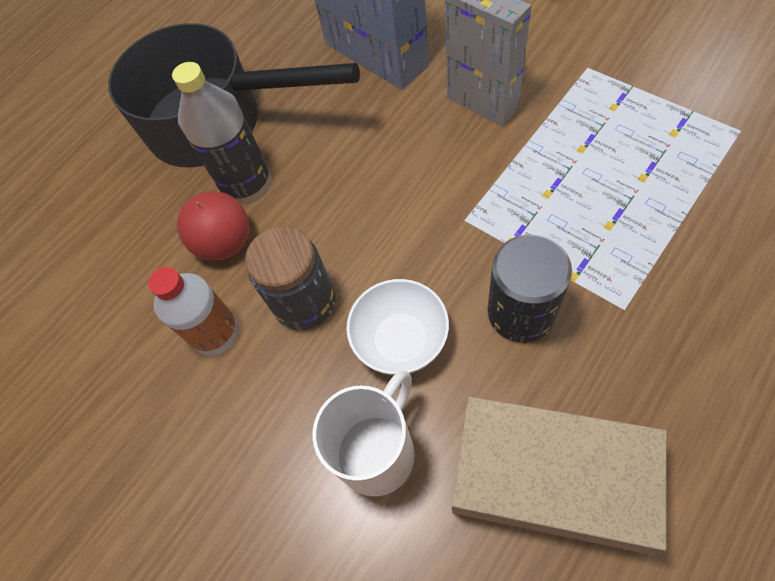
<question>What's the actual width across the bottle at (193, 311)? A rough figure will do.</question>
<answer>Probably around 6 cm.</answer>
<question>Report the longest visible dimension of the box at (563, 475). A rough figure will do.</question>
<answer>Approximately 18 cm.</answer>
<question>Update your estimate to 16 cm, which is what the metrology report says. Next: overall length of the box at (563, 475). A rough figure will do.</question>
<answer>The answer is 16 cm.</answer>
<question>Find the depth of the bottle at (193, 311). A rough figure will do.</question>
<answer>That's 53 cm.</answer>
